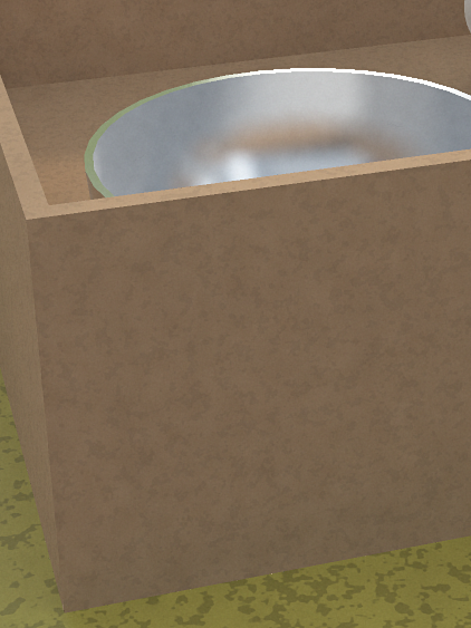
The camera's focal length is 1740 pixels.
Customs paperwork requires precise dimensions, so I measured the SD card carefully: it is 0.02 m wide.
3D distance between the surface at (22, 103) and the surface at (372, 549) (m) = 0.38
